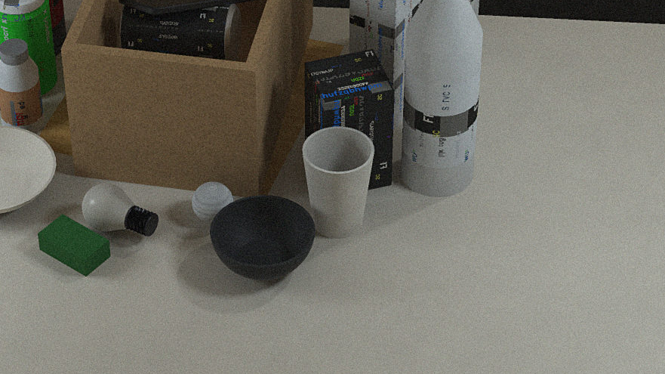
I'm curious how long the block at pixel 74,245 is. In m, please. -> About 0.07 m.
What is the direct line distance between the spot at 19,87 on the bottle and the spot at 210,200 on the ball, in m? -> About 0.26 m.
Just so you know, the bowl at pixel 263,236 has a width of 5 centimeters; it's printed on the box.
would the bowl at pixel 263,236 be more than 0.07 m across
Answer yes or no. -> No.
